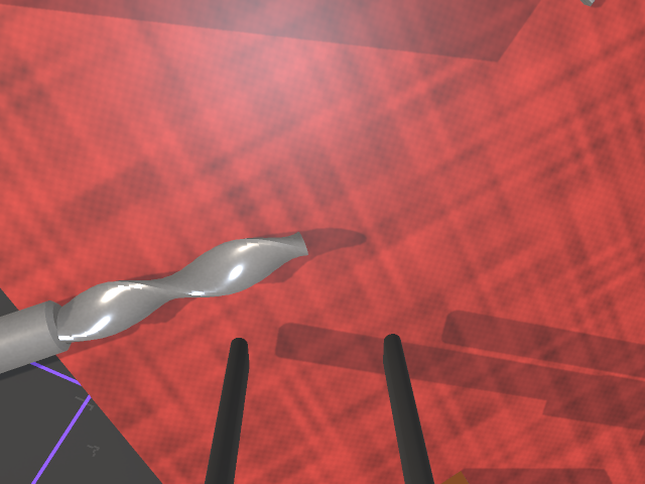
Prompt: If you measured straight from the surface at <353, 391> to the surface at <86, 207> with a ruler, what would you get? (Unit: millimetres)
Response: ~88 mm

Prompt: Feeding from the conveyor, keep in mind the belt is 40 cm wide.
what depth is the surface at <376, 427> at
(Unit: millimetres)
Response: ~175 mm

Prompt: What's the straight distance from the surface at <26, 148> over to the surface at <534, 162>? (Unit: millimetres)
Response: ~126 mm

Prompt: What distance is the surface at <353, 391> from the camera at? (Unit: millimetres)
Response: ~170 mm

